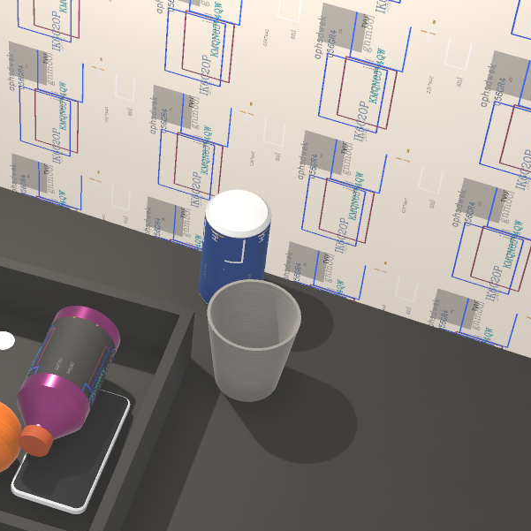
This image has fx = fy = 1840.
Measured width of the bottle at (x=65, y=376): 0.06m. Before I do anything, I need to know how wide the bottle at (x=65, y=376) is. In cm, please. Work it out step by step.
Real span = 6.0 cm (from the question)
There's nothing to calculate: the width is 6.0 cm.
